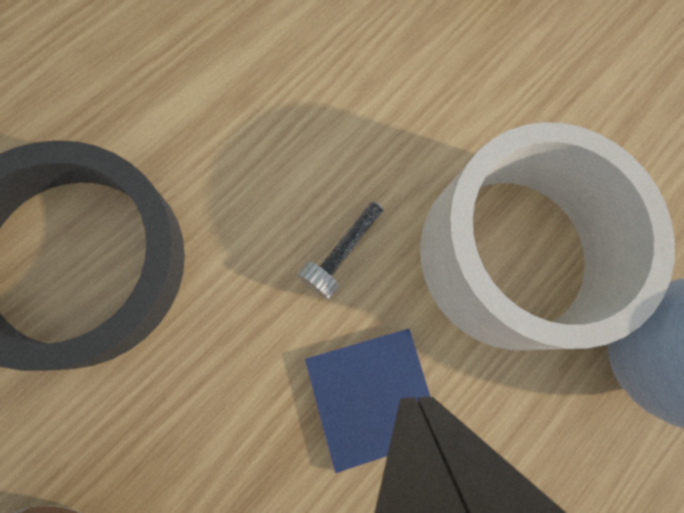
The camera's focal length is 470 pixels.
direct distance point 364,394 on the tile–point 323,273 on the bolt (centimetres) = 5.8
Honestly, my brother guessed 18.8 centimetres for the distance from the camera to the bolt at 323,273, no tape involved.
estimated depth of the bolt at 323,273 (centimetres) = 20.7
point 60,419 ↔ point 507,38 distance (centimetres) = 29.2
